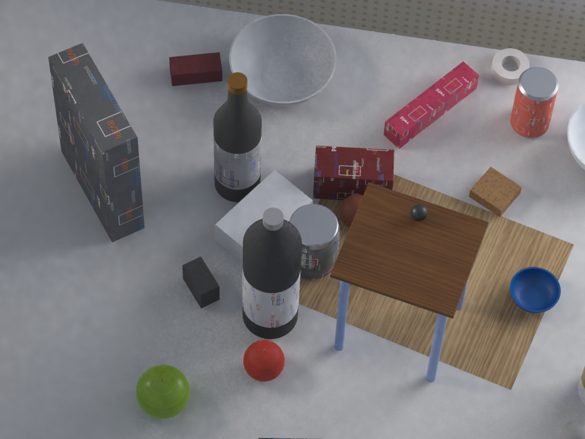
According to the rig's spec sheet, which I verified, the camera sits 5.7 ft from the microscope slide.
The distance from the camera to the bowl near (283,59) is 11.6 ft.
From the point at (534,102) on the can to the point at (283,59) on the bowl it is 1.5 ft.
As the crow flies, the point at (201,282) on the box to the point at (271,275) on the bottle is 0.7 ft.
